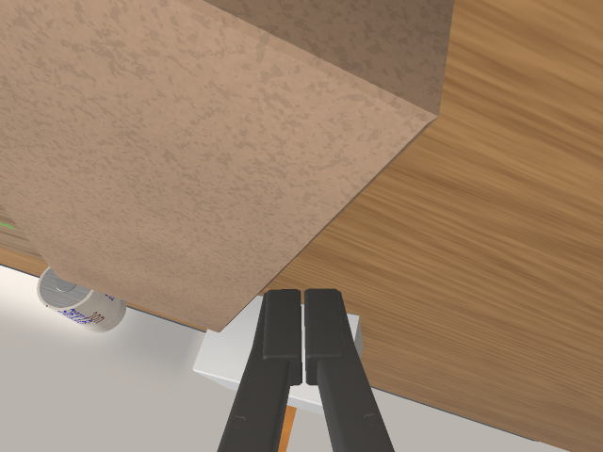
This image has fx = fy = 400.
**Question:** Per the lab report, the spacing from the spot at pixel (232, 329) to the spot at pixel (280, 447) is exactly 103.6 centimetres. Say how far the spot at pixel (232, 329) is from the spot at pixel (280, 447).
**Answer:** 103.6 centimetres

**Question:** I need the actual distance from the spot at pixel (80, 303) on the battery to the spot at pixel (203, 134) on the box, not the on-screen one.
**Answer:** 17.1 centimetres

